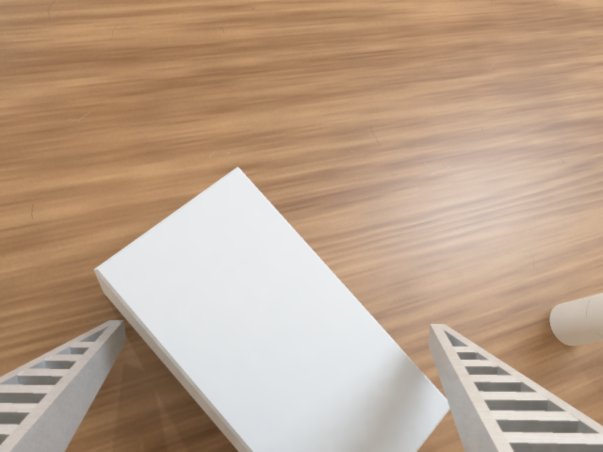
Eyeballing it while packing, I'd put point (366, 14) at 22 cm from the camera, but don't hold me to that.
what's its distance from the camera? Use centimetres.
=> 22.7
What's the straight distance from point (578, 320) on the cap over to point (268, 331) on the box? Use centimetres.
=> 12.1
